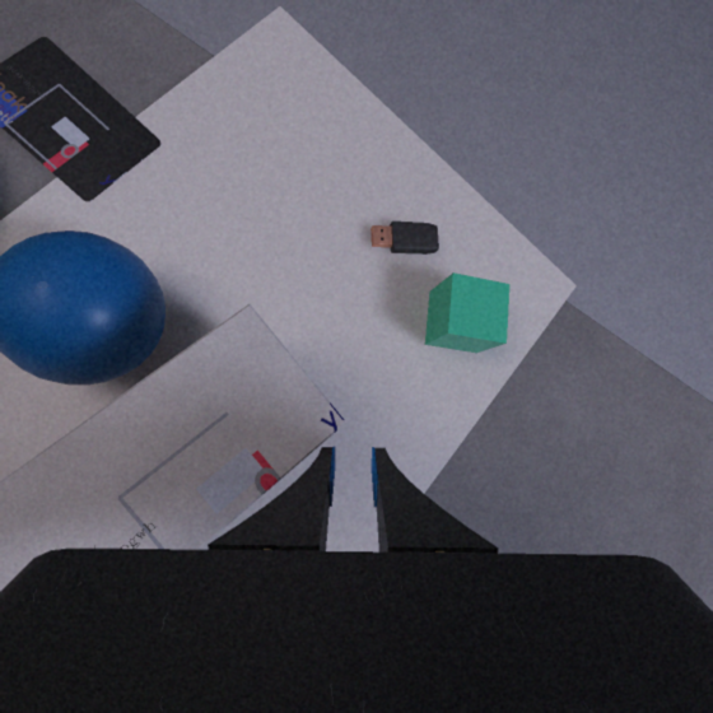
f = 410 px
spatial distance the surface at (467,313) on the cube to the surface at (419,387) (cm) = 5.2
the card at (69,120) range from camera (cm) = 22.6
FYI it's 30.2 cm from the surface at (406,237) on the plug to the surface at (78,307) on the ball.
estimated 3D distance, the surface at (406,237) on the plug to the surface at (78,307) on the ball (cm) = 30.2
